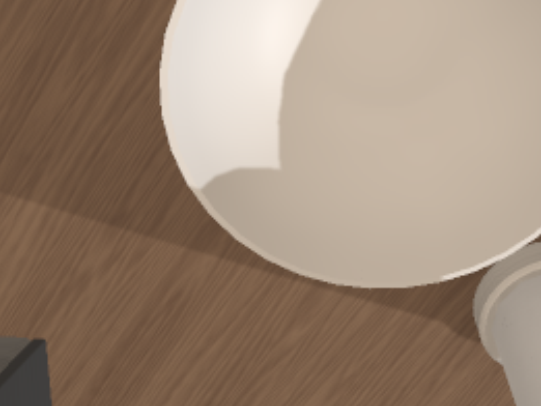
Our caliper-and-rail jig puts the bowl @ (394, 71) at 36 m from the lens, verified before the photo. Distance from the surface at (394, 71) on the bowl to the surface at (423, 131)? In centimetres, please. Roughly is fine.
About 4 cm
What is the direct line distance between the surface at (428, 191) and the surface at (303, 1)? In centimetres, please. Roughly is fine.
About 11 cm
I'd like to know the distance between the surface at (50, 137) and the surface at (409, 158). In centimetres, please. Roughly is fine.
About 18 cm
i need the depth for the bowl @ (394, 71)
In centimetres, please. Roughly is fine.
About 36 cm, going by the photo. Is 36 m a typo?
